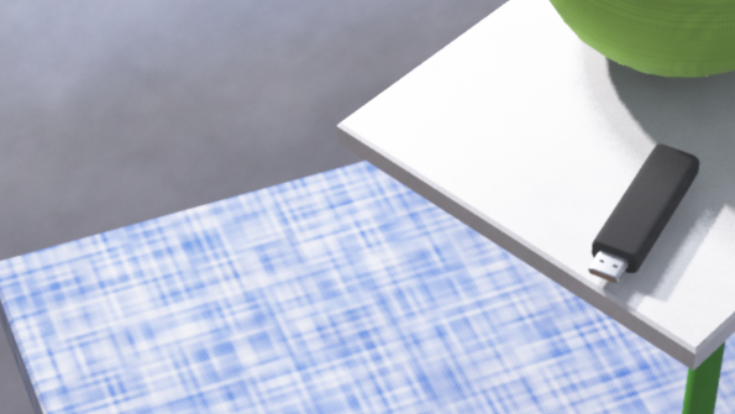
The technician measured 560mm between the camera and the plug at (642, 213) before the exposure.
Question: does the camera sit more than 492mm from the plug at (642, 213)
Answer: yes

